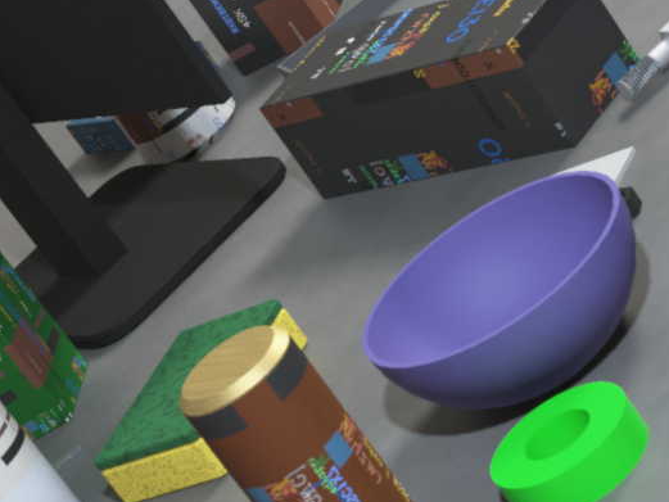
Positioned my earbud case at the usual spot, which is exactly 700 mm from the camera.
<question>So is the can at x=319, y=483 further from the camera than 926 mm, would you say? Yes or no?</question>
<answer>yes</answer>
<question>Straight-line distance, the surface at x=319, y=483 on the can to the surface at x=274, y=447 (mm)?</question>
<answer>They're about 24 mm apart.</answer>
